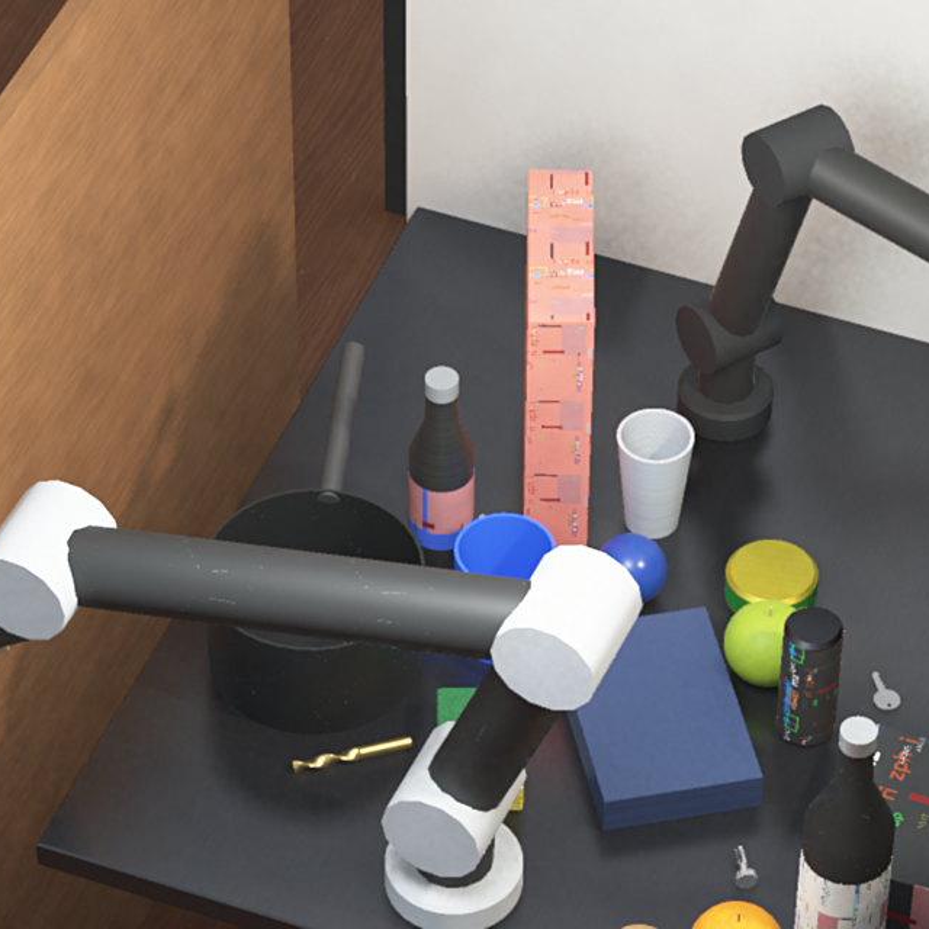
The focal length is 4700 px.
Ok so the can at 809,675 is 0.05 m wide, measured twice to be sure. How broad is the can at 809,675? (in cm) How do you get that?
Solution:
Physical size = 5.0 cm (as stated)
So the width is 5.0 cm.
